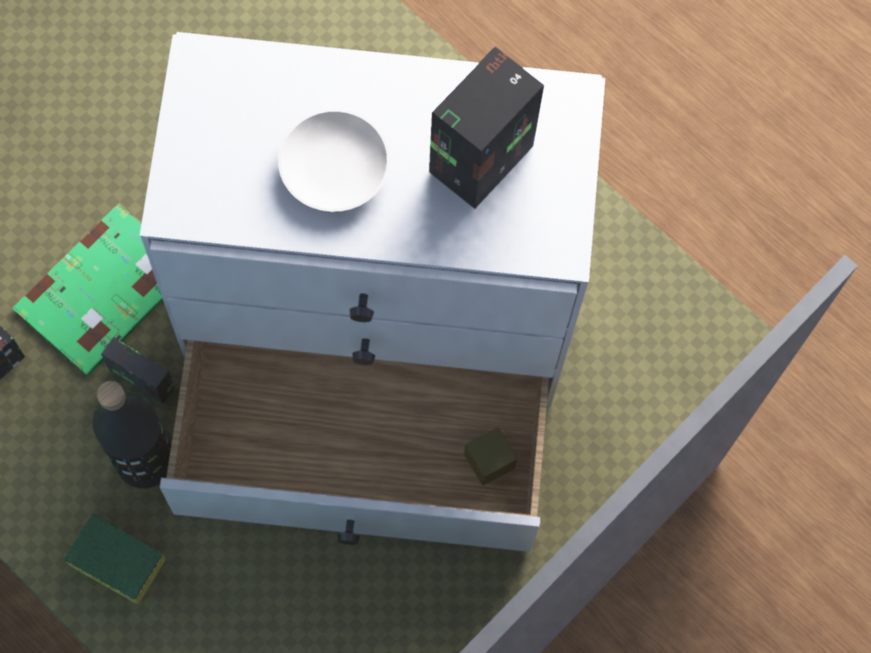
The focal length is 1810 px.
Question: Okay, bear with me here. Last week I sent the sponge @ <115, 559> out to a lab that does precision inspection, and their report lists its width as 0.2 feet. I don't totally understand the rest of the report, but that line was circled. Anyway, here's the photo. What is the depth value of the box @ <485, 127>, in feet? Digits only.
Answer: 5.2

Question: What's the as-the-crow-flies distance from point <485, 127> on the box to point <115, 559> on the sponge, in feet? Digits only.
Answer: 2.3

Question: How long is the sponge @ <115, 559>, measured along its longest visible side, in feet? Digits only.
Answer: 0.3

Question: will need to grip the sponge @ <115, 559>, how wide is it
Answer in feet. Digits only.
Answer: 0.2

